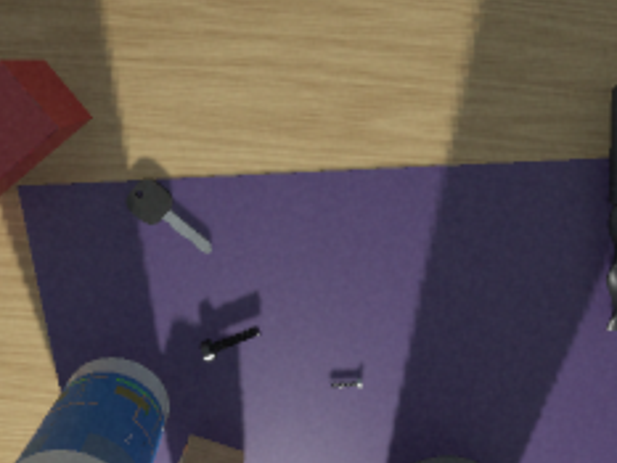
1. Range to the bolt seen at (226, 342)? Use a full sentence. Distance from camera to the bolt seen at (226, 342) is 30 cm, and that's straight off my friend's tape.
In camera coordinates, the bolt seen at (226, 342) has a depth of 30 cm.
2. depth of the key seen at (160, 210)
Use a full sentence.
The depth at the key seen at (160, 210) is 28 cm.
